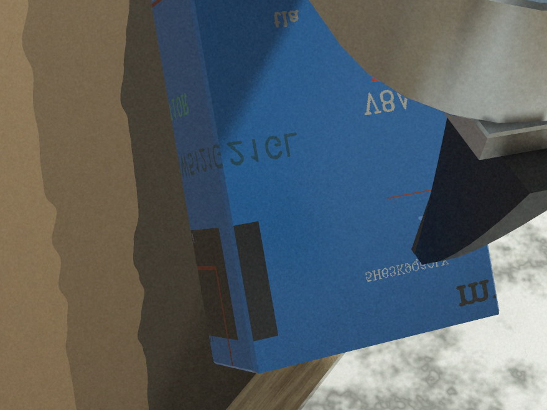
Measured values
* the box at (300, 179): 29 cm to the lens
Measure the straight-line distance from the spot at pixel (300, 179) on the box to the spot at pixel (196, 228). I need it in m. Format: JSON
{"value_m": 0.035}

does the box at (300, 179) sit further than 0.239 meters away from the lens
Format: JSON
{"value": true}

